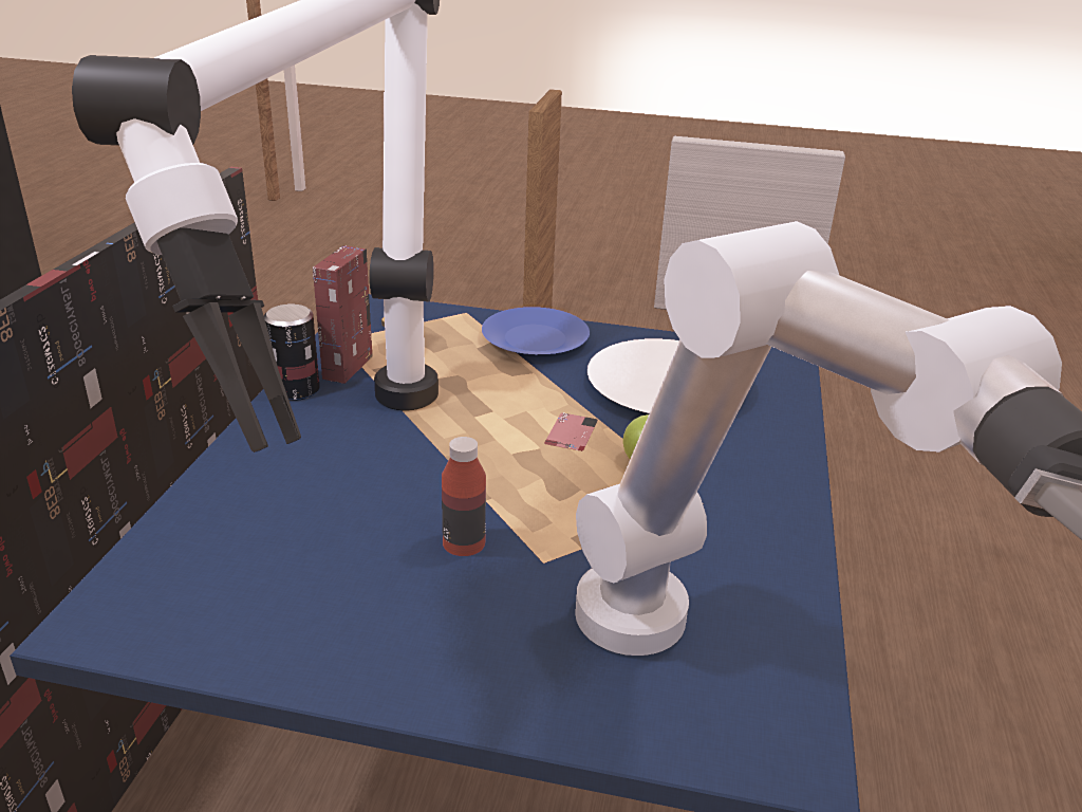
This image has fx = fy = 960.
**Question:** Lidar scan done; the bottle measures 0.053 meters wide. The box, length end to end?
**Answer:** 0.215 meters

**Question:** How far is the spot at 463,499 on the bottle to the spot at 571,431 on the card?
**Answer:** 0.348 meters

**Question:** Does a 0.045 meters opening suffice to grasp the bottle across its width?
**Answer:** No

